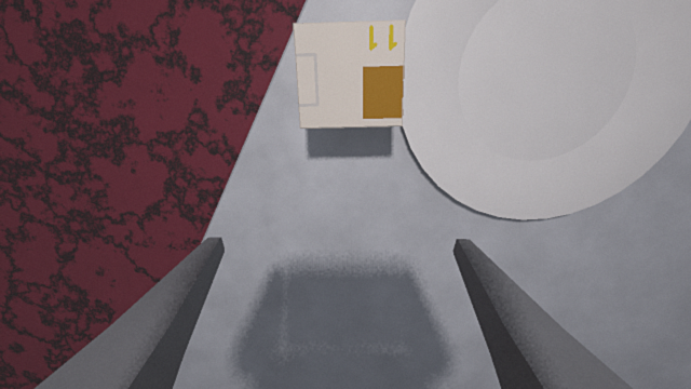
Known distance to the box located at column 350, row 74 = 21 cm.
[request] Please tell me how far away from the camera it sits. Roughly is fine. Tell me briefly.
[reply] Depth: 21 cm.
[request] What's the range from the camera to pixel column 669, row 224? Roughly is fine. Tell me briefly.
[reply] That's 33 cm.
